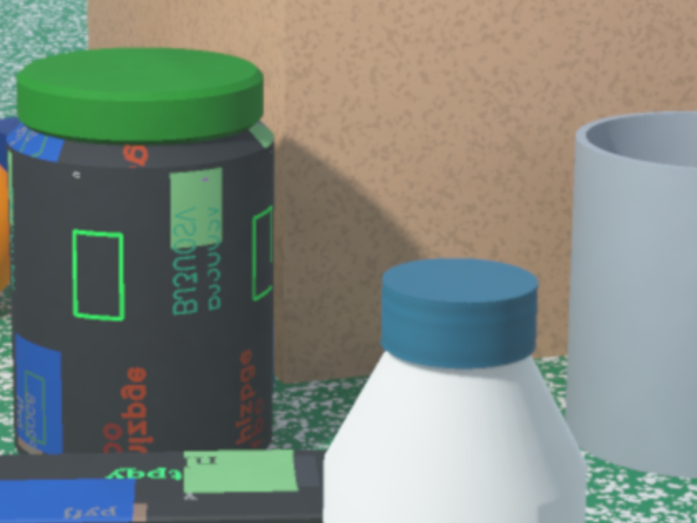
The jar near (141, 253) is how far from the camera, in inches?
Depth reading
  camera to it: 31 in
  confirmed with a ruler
No need to estimate: it's 31 in.
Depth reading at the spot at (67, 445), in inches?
That's 32 in.
